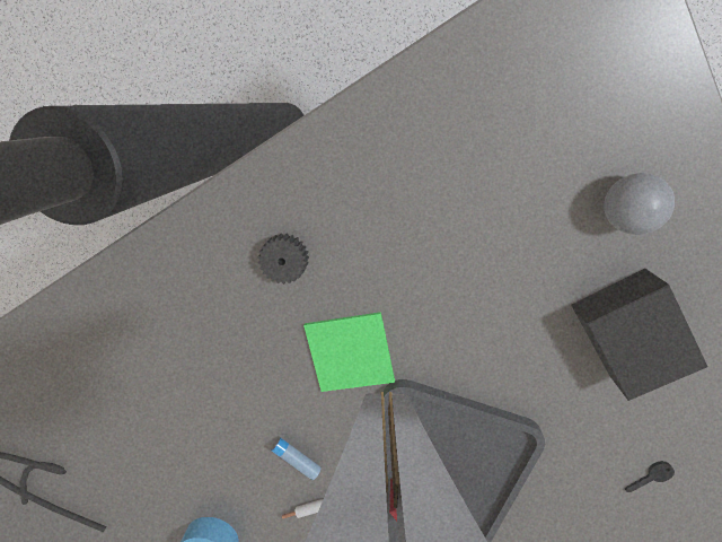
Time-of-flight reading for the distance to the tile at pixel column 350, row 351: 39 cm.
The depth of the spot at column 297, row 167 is 34.6 cm.
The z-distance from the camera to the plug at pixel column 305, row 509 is 44.6 cm.
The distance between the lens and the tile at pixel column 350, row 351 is 39 cm.
